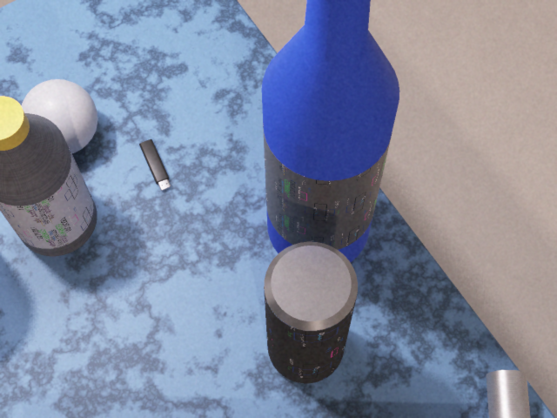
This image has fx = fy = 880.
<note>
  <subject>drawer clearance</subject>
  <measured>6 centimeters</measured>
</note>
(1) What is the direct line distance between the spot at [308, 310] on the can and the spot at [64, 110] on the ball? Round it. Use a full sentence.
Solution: From the spot at [308, 310] on the can to the spot at [64, 110] on the ball it is 26 centimeters.
